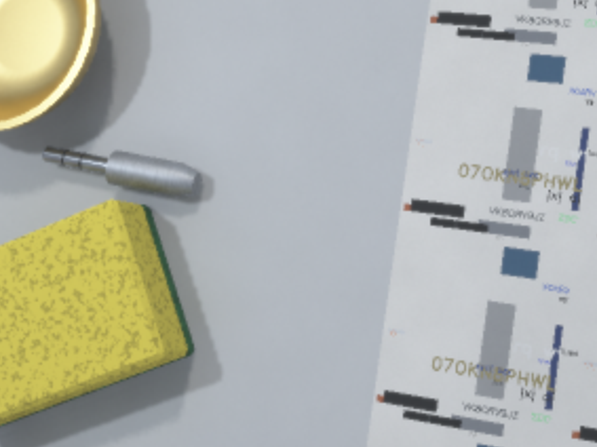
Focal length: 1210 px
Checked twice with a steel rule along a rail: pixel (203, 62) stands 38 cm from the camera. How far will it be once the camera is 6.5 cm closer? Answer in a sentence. That would be 31.5 cm.
